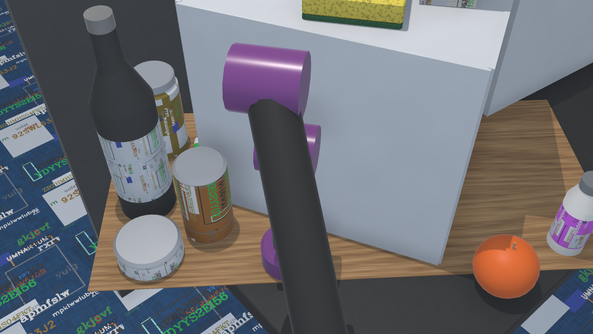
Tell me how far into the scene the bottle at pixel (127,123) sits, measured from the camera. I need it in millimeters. 715 mm.
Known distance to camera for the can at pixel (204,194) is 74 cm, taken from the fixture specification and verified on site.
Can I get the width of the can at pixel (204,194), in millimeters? 64 mm.
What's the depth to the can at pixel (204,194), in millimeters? 740 mm.
